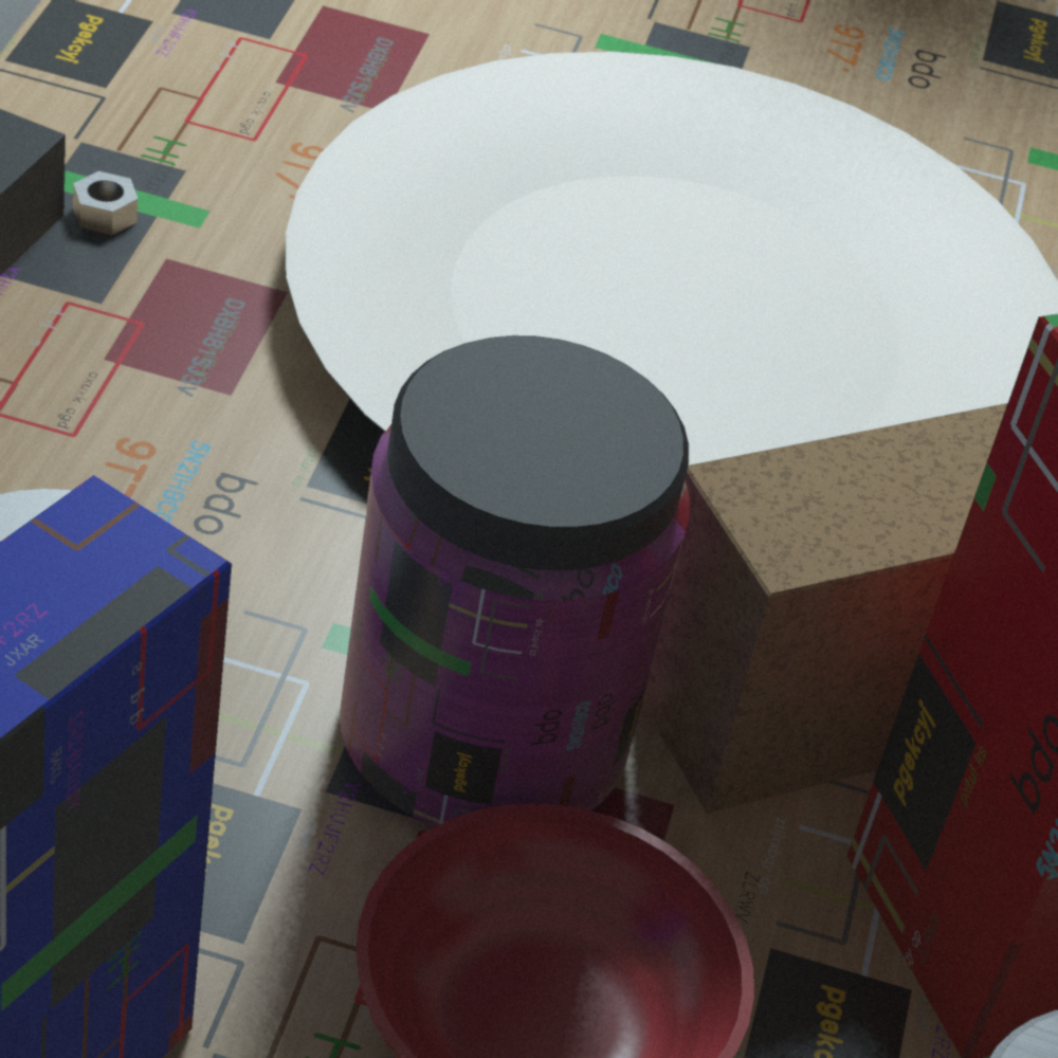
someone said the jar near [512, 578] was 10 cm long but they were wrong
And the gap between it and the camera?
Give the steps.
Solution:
Real span ≈ 12.5 cm
Opposite edges: (488, 808), (550, 338)
Apparent span = √((550 − 488)² + (808 − 338)²) = 474 px
Focal length ≈ 2580 px
Distance = focal length × real span ÷ apparent span = 2580 × 12.5 ÷ 474 = 68.0 cm
